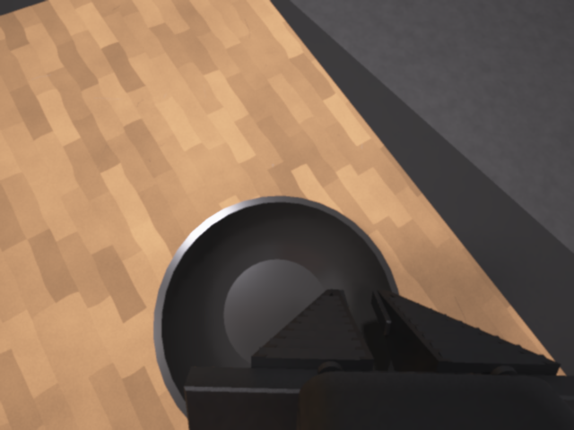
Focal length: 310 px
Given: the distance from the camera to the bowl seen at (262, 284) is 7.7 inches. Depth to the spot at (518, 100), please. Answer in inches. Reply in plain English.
67.8 inches.

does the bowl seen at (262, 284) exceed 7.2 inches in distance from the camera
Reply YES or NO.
YES

